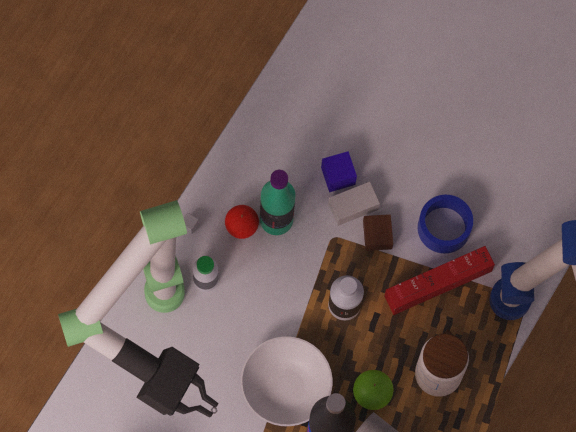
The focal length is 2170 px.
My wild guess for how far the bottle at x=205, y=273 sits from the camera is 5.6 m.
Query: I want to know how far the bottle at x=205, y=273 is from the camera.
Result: 3.74 m, roughly.
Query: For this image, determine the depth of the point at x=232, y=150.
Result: 3.91 m.
